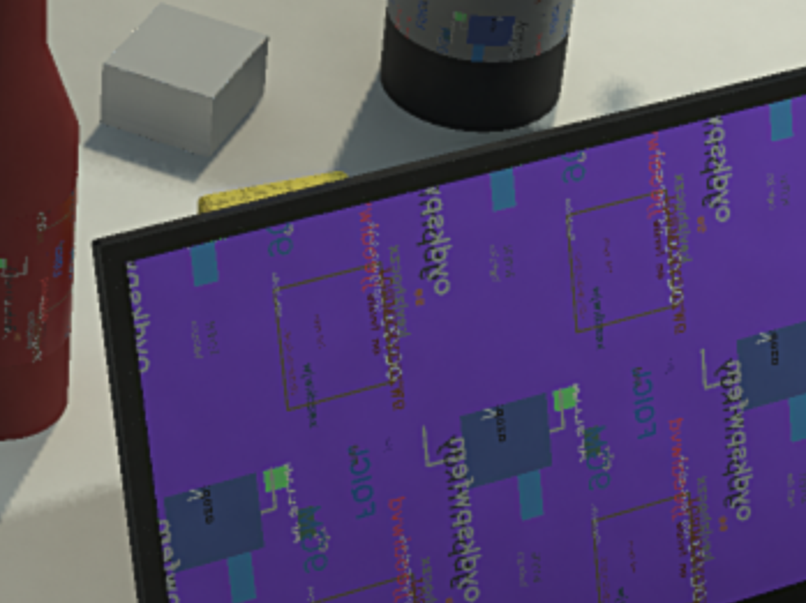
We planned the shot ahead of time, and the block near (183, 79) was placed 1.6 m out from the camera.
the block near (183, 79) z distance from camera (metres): 1.6
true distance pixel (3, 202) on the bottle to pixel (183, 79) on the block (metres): 0.25
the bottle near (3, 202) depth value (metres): 1.37
